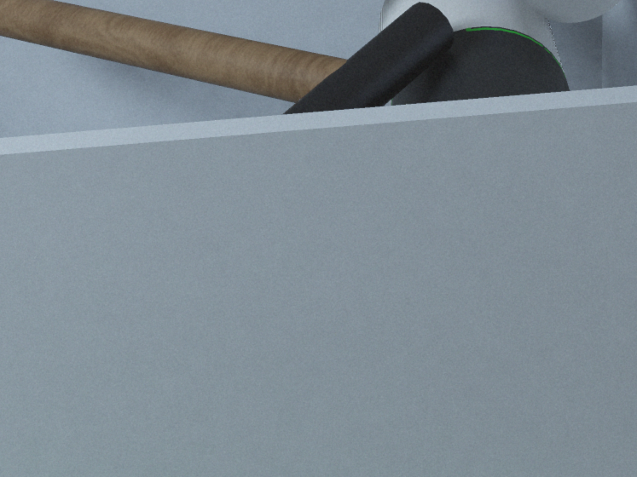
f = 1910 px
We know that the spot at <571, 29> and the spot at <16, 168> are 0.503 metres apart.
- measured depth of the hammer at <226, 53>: 0.934 metres.
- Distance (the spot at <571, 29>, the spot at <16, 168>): 0.503 metres.
